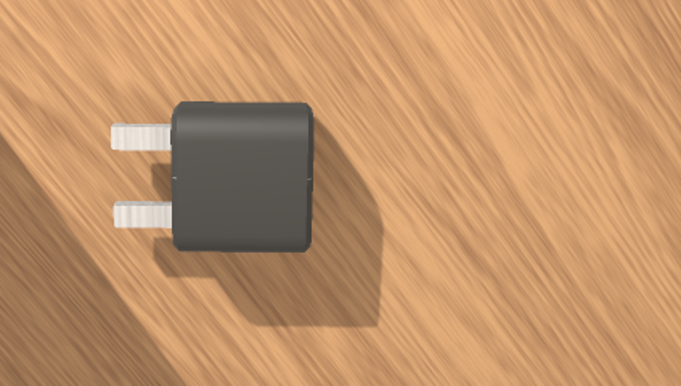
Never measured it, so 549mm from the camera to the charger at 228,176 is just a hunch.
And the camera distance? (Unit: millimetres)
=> 275
